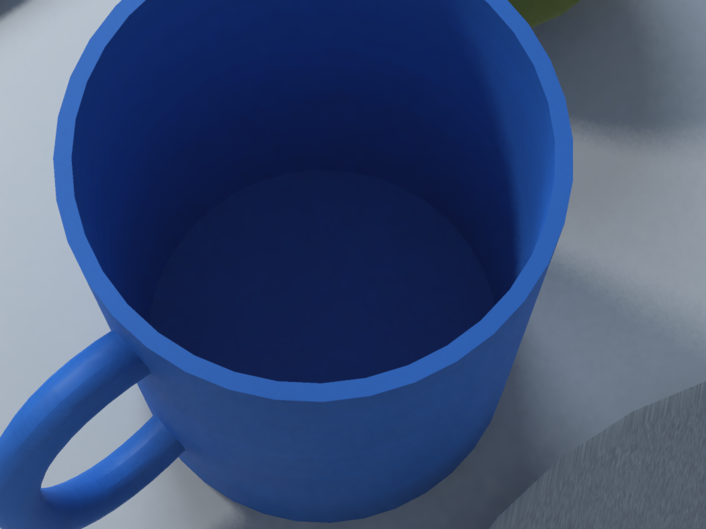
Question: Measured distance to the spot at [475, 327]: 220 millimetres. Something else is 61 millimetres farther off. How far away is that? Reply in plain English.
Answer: It works out to 281 millimetres.

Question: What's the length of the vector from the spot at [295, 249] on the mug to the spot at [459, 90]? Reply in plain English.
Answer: I get 65 millimetres.

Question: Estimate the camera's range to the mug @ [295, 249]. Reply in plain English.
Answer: That's 321 millimetres.

